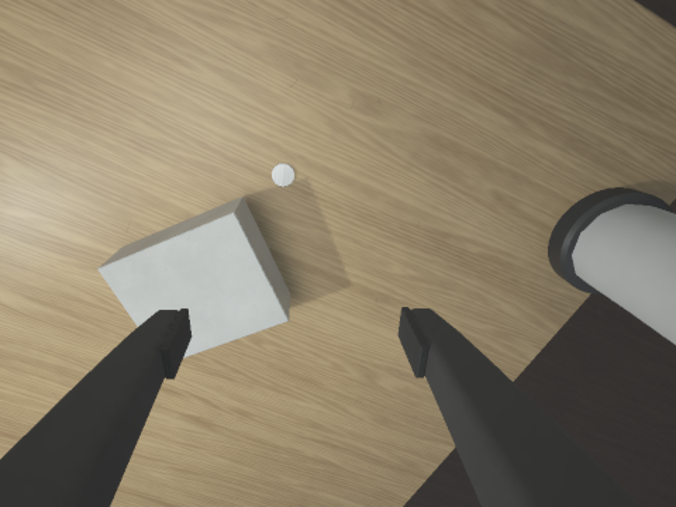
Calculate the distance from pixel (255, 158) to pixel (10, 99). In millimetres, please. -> 187 millimetres
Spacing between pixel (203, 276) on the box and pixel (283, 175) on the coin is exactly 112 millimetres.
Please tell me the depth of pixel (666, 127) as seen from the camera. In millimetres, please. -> 349 millimetres
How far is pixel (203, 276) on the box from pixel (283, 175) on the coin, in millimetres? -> 112 millimetres
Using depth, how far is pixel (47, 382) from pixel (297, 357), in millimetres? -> 288 millimetres
